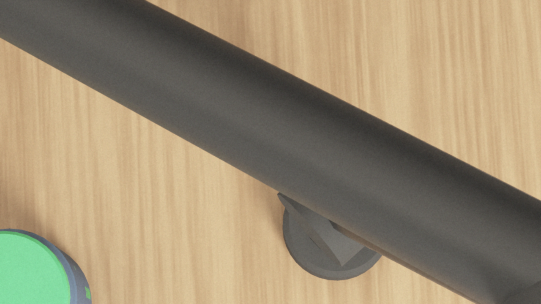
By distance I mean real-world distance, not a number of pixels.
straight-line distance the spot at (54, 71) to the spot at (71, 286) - 187 millimetres
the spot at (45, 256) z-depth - 987 millimetres
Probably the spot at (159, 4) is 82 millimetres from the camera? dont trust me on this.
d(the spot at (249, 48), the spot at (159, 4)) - 72 millimetres
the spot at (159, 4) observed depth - 1125 millimetres
